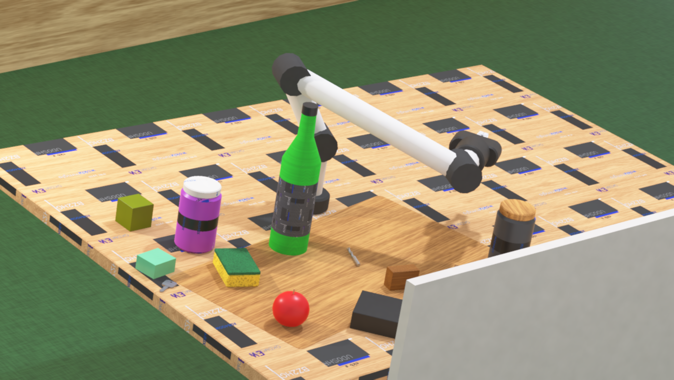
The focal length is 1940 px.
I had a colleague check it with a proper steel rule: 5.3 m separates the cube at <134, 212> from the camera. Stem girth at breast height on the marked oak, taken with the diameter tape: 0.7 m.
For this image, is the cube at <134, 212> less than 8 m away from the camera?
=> yes
